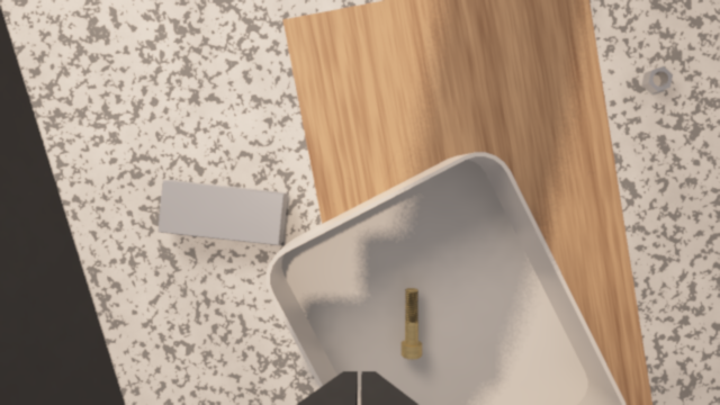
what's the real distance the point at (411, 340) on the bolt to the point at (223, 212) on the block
About 161 millimeters apart.
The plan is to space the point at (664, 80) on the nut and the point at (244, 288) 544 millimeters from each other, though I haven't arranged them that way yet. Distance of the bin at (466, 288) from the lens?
350 millimeters or so.
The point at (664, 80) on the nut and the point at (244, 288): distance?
roughly 343 millimeters
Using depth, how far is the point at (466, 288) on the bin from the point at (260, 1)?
approx 258 millimeters
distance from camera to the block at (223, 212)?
Looks like 328 millimeters.
